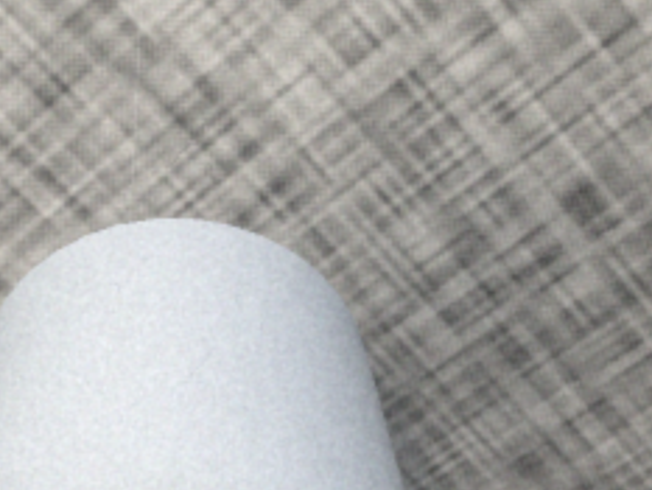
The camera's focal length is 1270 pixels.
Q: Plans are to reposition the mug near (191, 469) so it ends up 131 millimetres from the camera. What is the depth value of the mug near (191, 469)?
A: 165 millimetres
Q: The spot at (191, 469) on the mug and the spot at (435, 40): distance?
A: 93 millimetres
